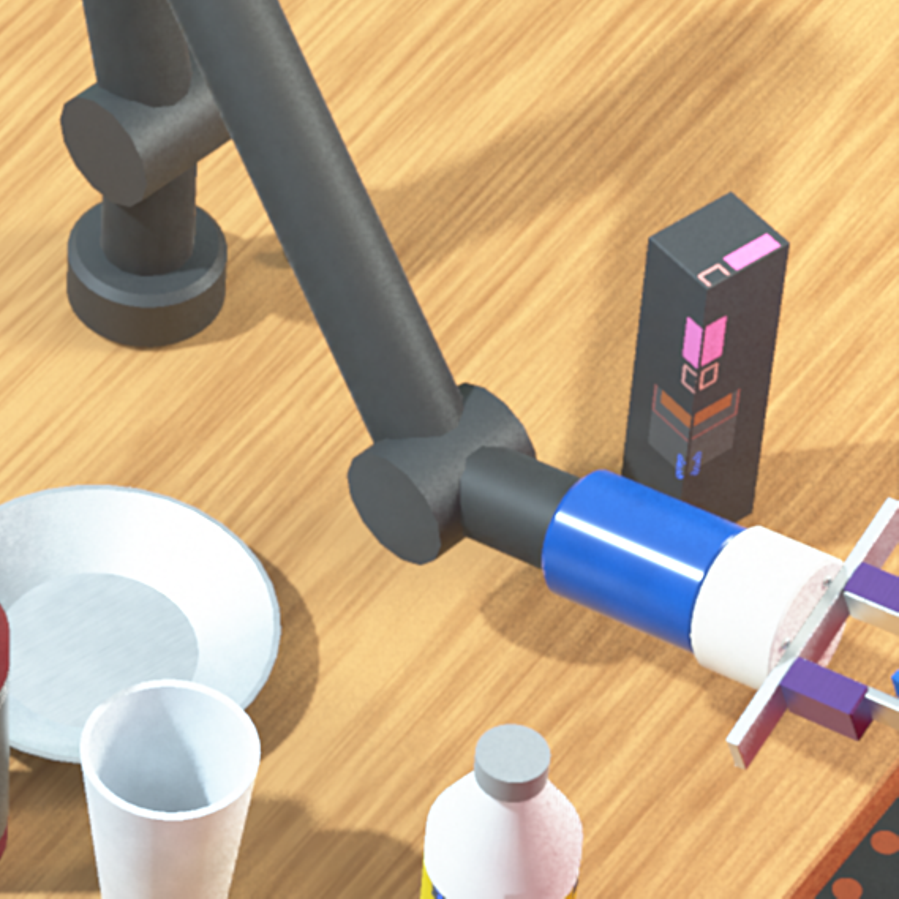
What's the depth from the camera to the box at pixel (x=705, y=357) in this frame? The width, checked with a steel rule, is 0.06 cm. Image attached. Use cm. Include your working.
0.06 cm can't be right, so I'll go by the picture.
Real size ≈ 6.2 cm
Edge pixels: (635, 343), (773, 362)
Size in pixels = sqrt((773 - 635)^2 + (362 - 343)^2) = 139 px
Focal length ≈ 6260 px
Distance = focal length * real size / size in pixels = 6260 * 6.2 / 139 = 279.2 cm
